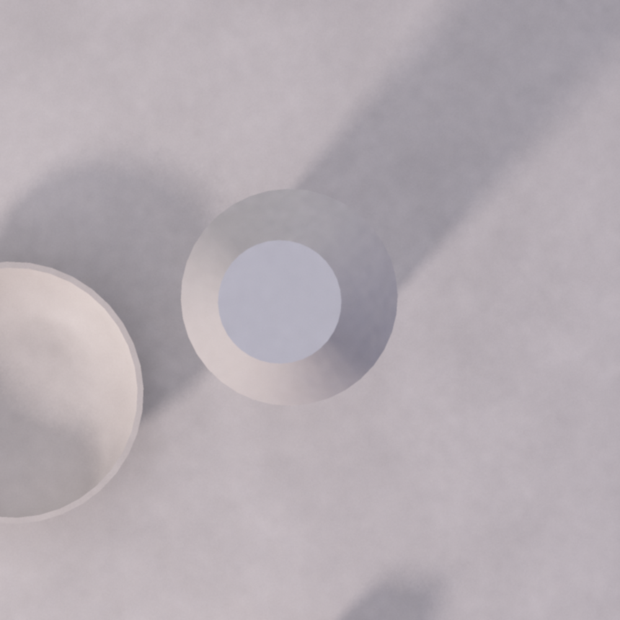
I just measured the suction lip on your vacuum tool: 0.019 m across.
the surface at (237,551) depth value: 0.564 m
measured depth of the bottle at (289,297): 0.26 m
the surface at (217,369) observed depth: 0.369 m
